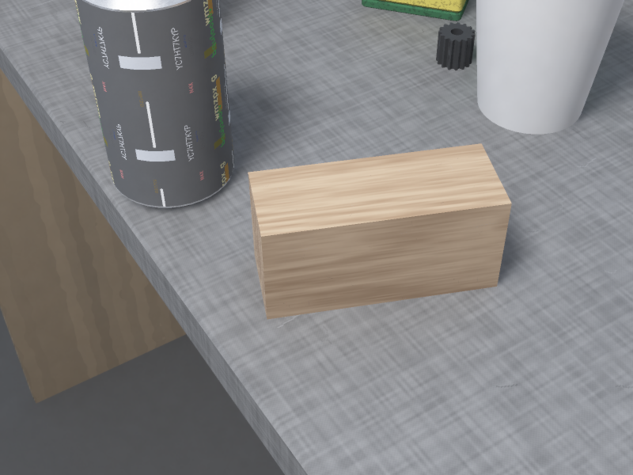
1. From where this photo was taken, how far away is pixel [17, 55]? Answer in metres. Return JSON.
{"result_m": 0.596}
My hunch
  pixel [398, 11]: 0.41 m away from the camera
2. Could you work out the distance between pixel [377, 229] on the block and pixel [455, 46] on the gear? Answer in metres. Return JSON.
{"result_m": 0.206}
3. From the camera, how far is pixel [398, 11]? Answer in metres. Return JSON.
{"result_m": 0.627}
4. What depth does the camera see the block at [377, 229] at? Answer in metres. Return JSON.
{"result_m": 0.405}
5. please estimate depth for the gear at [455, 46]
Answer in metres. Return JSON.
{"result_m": 0.568}
